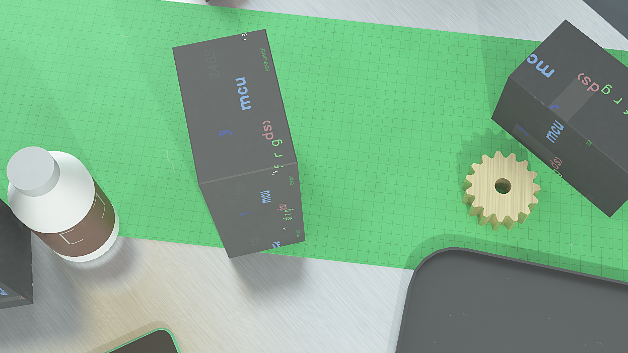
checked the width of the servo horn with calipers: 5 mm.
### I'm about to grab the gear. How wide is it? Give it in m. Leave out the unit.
0.057

